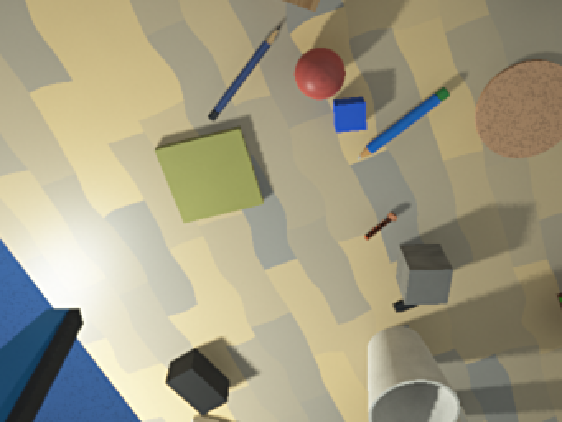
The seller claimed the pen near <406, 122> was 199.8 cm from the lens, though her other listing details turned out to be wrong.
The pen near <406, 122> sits 41.8 cm from the camera.
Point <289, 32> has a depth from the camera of 38.6 cm.
